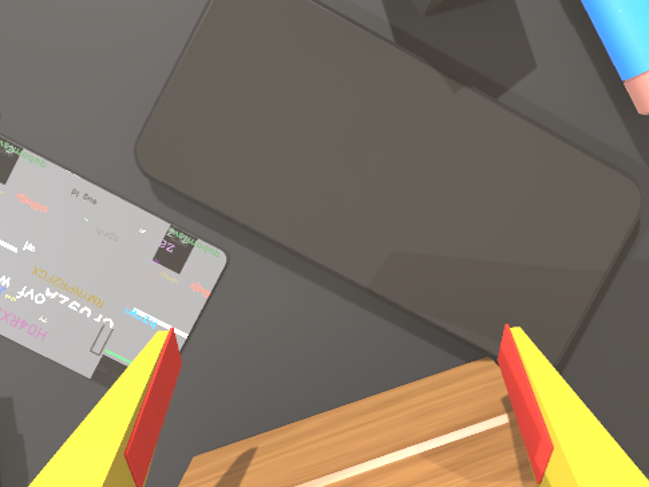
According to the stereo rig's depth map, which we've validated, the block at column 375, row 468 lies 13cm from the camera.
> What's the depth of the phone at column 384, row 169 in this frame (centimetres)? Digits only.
15.3
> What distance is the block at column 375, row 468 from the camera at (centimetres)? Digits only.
13
